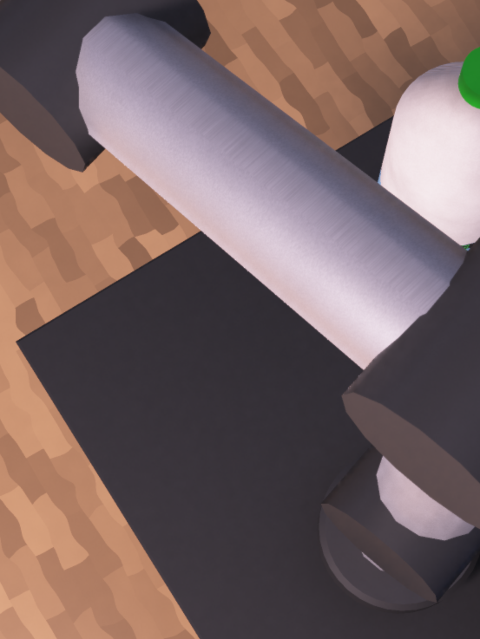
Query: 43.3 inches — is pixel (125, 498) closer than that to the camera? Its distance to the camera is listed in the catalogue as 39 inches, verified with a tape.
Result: Yes.
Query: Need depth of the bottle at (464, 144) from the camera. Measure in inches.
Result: Roughly 30.5 inches.
